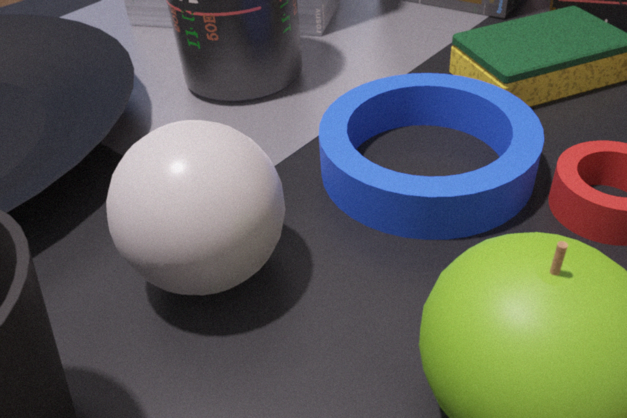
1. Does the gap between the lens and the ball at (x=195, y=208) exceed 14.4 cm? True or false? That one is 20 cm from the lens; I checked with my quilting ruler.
True.
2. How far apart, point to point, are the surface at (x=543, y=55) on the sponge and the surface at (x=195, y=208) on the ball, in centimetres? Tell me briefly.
Straight line: 22.4 cm.
